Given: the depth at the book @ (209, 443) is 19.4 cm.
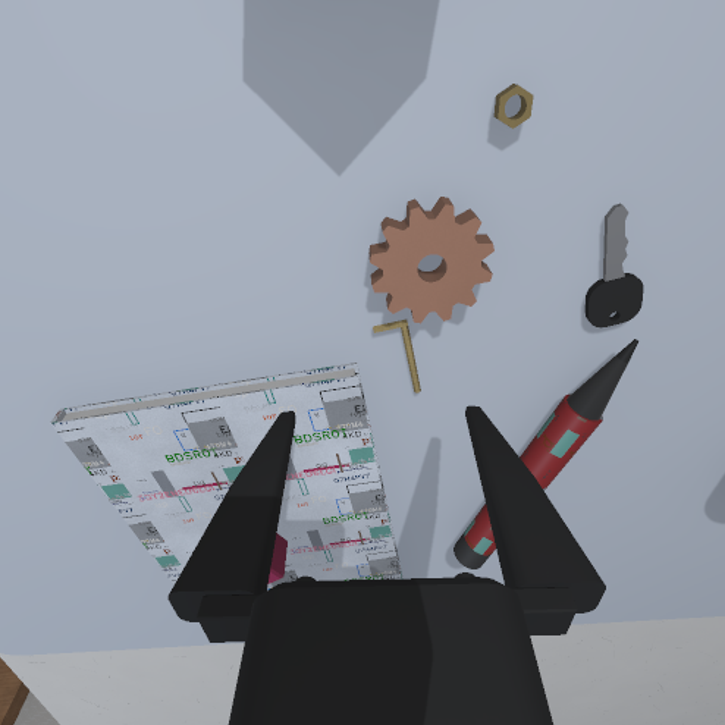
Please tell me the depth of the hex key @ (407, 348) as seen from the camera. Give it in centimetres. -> 17.9 cm
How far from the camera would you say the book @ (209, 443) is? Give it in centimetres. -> 19.4 cm
